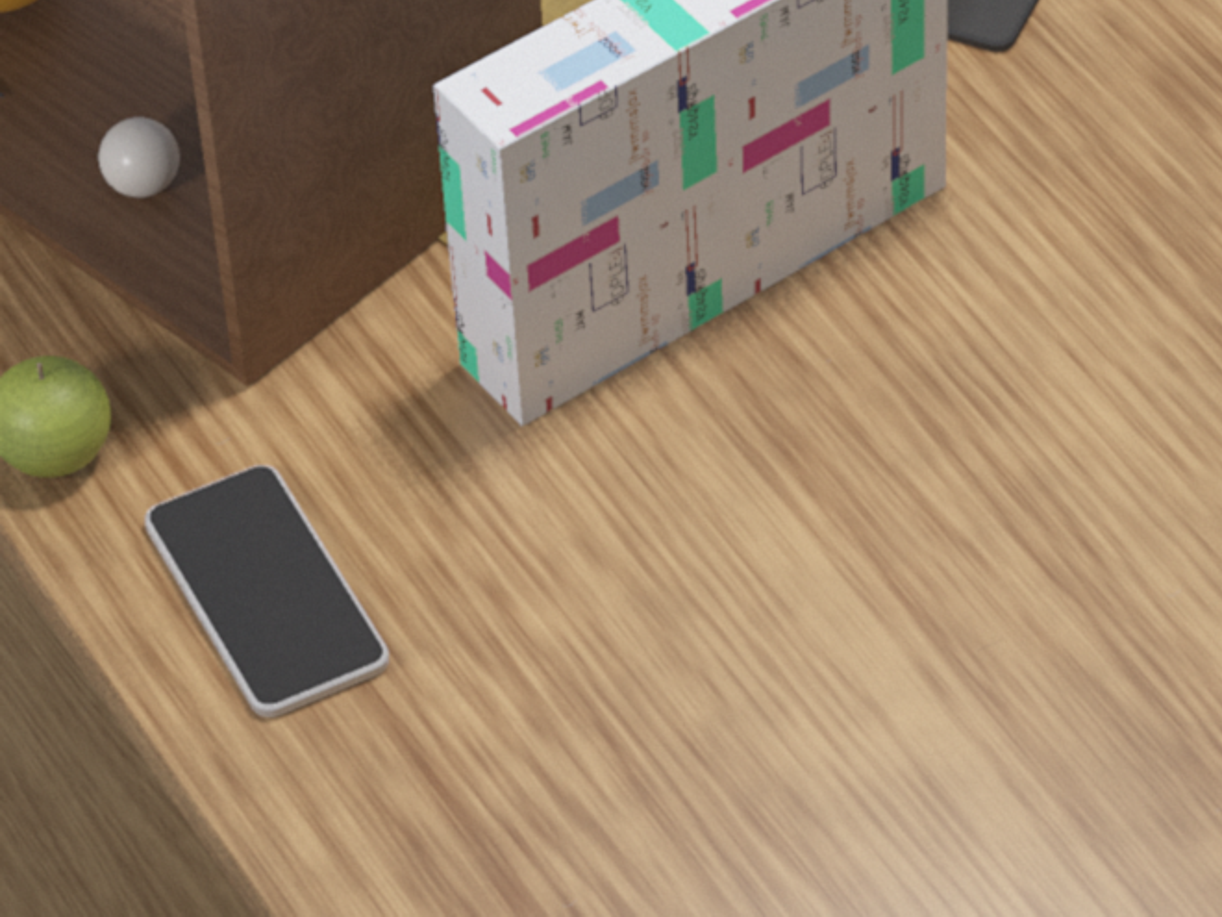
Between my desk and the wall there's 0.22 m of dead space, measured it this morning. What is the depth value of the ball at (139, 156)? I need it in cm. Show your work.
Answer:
Physical size ≈ 4.0 cm
Edge pixels: (100, 156), (178, 156)
Size in the image = 178 − 100 = 78 px
Focal length ≈ 5330 px
Depth = focal length × physical size / size in the image = 5330 × 4.0 / 78 = 273.3 cm
